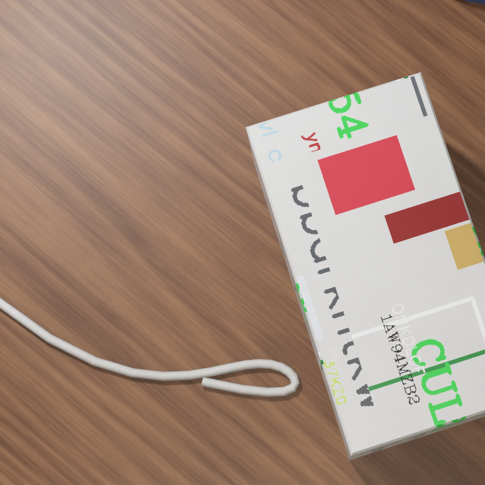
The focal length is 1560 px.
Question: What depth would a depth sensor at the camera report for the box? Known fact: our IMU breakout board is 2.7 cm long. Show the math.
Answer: True size ≈ 12.6 cm
Edges: (333, 100), (441, 430)
Size in the image = sqrt((441 - 333)^2 + (430 - 100)^2) = 347 px
Distance from the camera = focal length * true size / size in the image = 1560 * 12.6 / 347 = 56.6 cm
